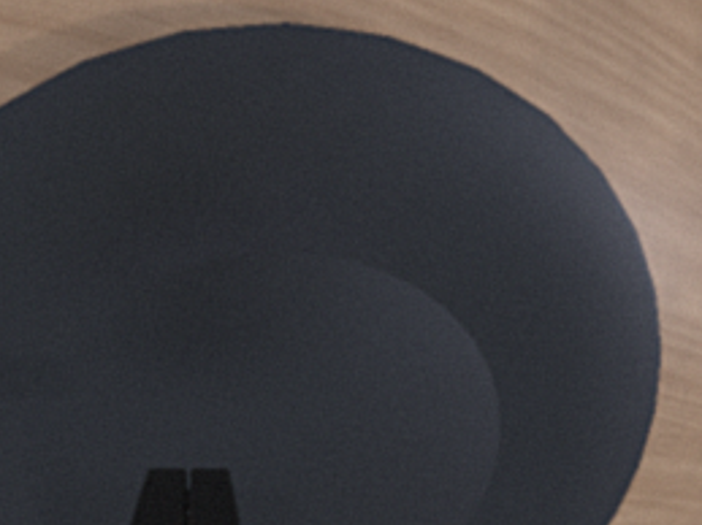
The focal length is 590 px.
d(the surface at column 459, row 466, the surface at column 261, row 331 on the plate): 3.2in
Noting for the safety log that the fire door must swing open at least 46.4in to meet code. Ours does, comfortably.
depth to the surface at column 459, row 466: 7in
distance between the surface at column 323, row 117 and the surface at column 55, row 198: 2.5in
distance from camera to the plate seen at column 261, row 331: 5.8in
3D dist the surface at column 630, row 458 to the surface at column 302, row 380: 4.7in
